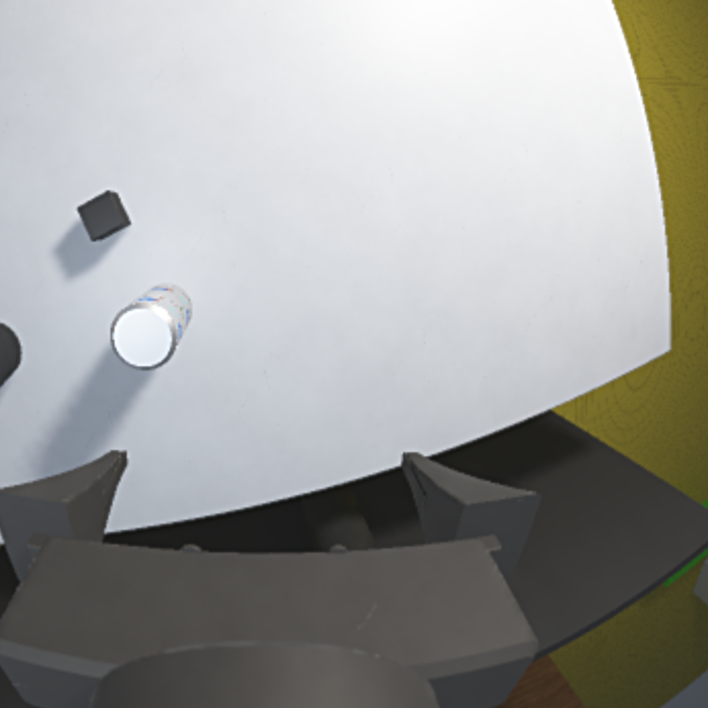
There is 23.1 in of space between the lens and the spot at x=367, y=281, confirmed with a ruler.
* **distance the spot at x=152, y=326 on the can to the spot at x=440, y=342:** 15.3 in
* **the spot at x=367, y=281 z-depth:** 23.1 in
